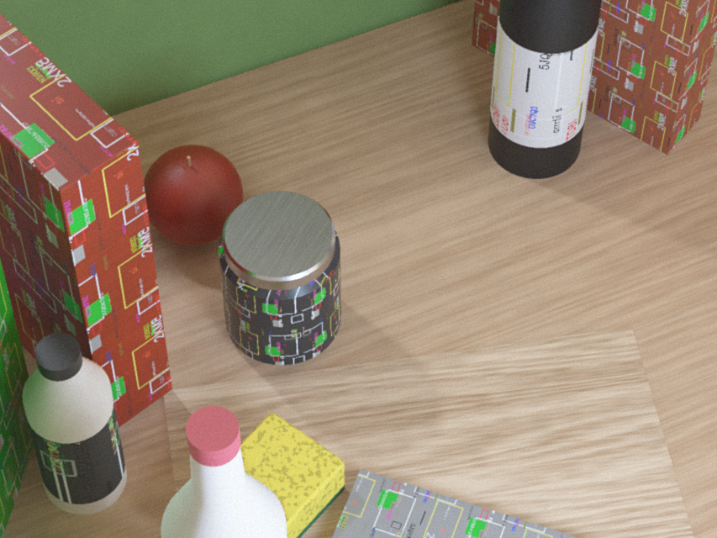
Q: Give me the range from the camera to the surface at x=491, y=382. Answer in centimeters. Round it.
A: 149 centimetres
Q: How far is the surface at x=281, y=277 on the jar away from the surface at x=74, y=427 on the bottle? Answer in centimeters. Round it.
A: 19 centimetres
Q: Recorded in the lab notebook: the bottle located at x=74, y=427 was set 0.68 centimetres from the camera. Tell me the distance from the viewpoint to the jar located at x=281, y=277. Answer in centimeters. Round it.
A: 141 centimetres
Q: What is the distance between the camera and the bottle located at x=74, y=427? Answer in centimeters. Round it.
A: Roughly 133 centimetres. The 0.68 centimetres figure must have the wrong number or unit.
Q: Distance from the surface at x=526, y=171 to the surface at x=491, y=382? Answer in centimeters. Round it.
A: 20 centimetres
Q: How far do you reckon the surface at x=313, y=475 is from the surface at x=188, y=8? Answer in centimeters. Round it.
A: 41 centimetres
